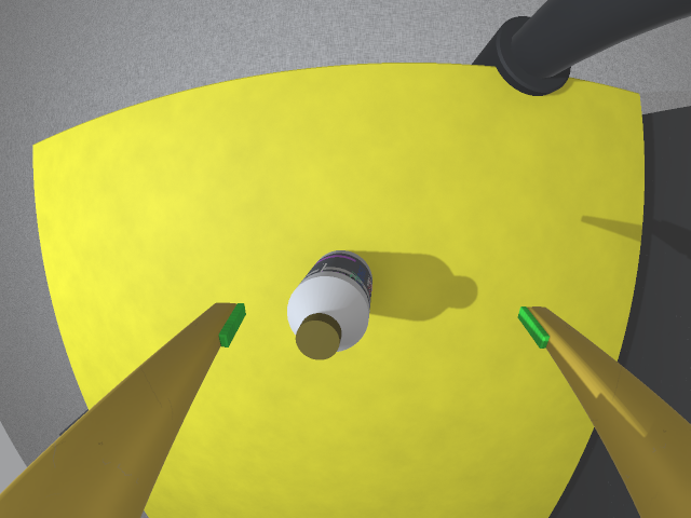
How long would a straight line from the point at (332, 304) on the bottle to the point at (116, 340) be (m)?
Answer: 0.396 m
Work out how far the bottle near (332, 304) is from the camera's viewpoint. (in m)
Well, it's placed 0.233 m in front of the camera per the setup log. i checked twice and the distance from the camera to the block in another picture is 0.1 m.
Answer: 0.233 m
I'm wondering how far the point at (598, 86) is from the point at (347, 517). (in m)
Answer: 0.717 m
